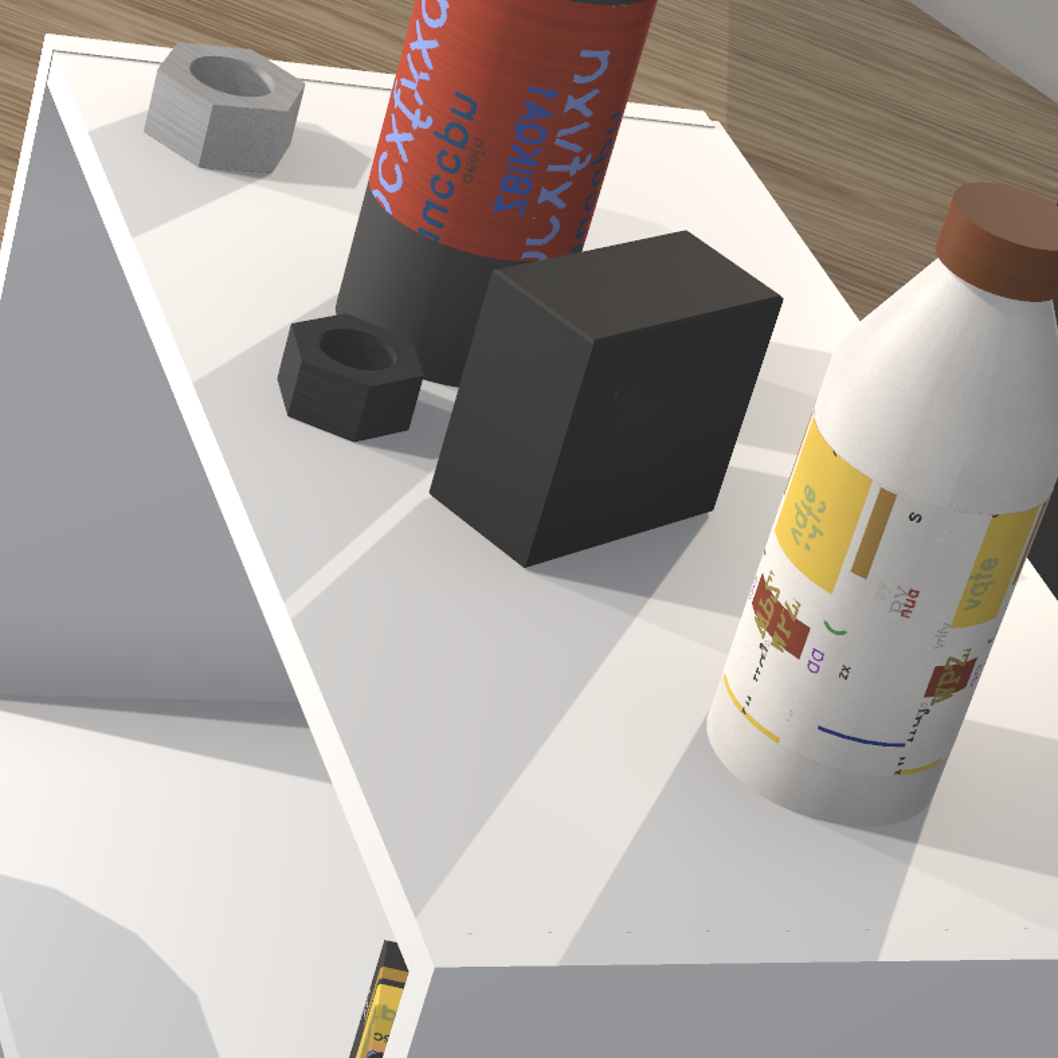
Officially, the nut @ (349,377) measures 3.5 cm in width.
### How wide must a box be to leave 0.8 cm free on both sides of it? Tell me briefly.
Going by the figure you gave, it's 5.1 cm.

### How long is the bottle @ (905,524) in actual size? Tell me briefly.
The overall length of the bottle @ (905,524) works out to 15.3 cm.

